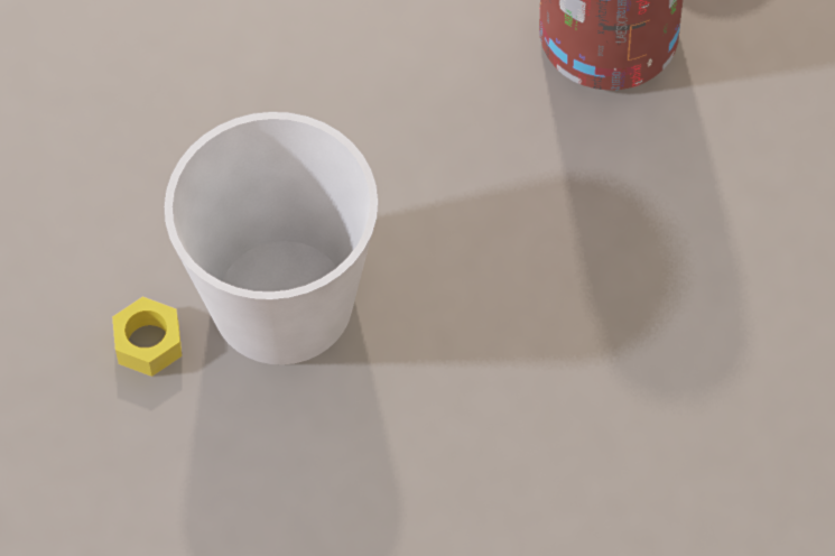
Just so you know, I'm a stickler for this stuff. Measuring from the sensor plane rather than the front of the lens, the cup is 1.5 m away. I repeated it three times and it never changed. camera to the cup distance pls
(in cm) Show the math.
Distance ≈ 150.0 cm (given)
No estimate is needed, so the answer is 150.0 cm.
